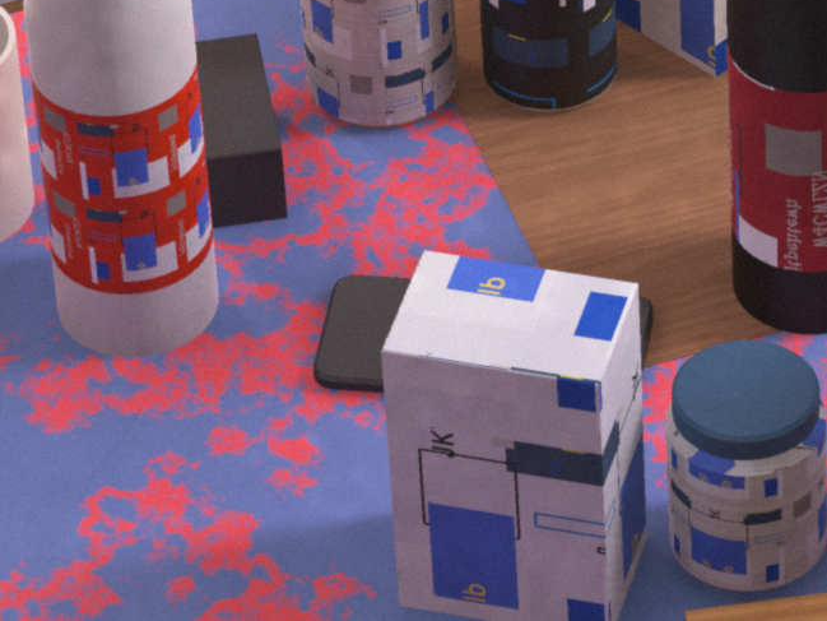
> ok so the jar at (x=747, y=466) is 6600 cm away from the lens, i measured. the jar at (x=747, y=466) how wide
7 cm
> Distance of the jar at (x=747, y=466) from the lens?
I think there's been a mix-up: it looks like 290 cm, not 6600 cm.
